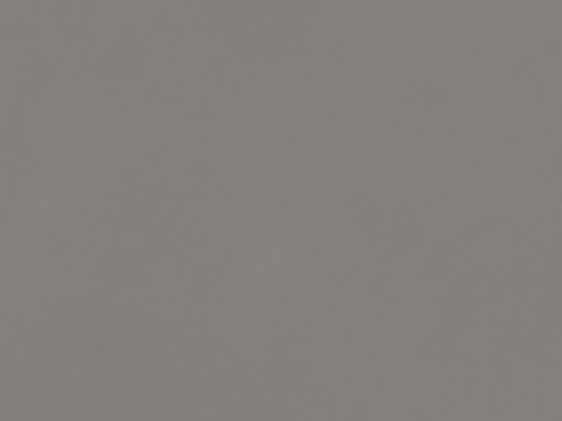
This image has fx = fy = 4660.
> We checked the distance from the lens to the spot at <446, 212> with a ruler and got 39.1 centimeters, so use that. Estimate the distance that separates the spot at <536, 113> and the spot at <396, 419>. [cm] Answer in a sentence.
I get 3.7 centimeters.
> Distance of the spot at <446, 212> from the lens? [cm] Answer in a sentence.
You said it's 39.1 centimeters.
